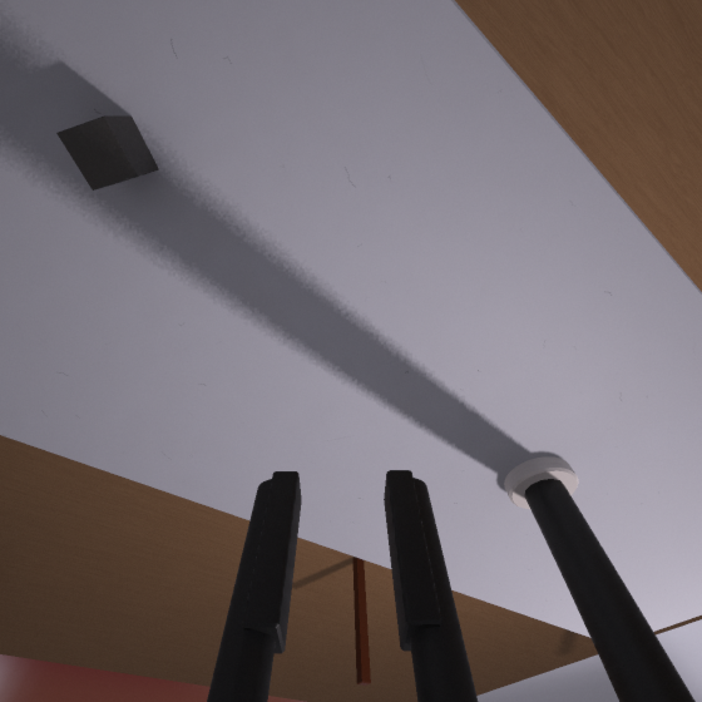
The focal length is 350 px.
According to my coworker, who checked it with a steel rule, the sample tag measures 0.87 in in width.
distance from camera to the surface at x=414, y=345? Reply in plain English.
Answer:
The surface at x=414, y=345 sits 13.9 in from the camera.
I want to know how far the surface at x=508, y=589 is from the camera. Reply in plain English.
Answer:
The surface at x=508, y=589 sits 26.5 in from the camera.
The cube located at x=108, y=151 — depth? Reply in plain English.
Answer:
Relative to the camera, the cube located at x=108, y=151 sits at a depth of 8.8 in.
